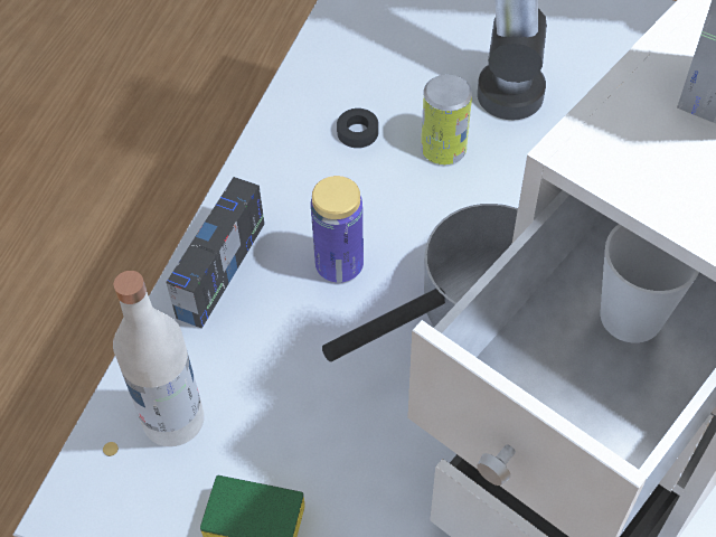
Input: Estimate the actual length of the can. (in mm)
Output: 130 mm, roughly.
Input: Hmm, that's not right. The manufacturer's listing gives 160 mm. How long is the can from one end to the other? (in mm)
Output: 160 mm, going by the figure you gave.
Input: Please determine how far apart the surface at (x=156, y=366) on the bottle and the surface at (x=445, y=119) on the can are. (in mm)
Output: It comes to 675 mm.
